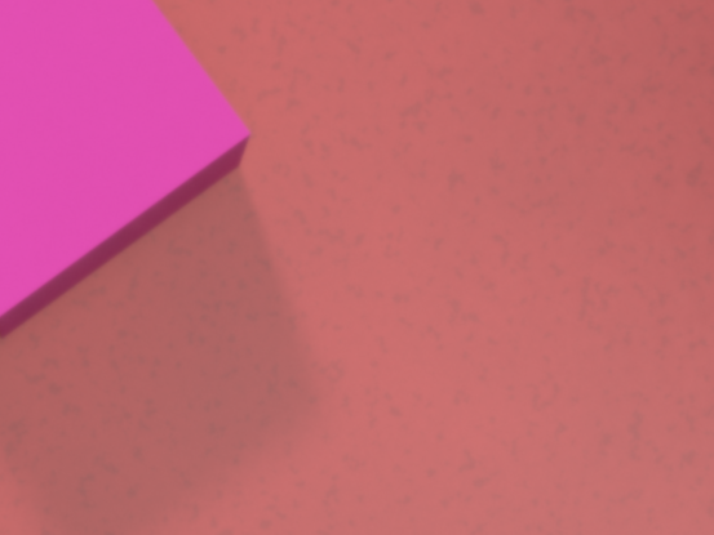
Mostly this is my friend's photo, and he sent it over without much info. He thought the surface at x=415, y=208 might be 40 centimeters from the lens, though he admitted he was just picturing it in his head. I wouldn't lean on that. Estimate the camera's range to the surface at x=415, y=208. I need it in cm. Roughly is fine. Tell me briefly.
Approximately 53 centimeters.
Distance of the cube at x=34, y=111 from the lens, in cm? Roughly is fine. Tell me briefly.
Roughly 50 centimeters.
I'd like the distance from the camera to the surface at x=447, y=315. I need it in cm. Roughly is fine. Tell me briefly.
53 centimeters.
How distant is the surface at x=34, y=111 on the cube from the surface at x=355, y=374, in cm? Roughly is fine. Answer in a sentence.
I get 6 centimeters.
